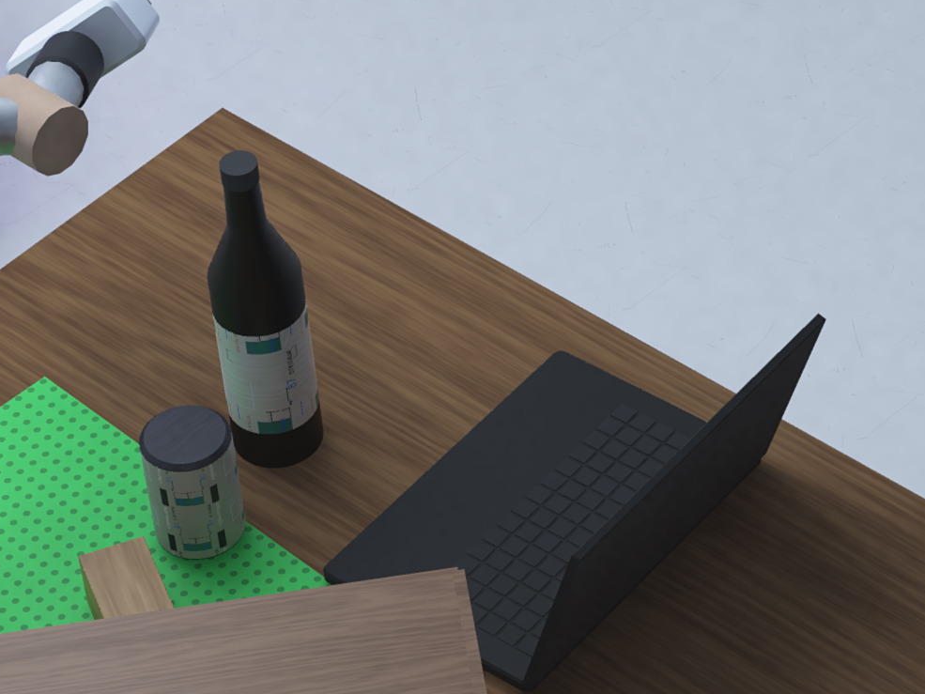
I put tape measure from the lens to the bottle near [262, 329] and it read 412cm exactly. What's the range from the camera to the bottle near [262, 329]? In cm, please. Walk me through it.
Depth = 412.0 cm, as given
There's nothing to calculate: the depth is 412.0 cm.
